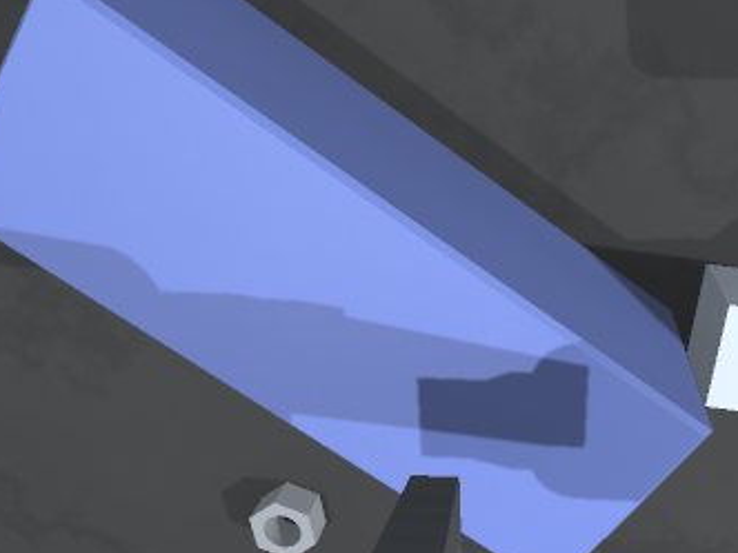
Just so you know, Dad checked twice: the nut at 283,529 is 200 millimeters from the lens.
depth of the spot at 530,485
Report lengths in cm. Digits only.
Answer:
11.6
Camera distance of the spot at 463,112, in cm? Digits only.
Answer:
14.6
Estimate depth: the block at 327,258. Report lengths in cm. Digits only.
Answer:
11.1
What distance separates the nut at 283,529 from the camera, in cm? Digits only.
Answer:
20
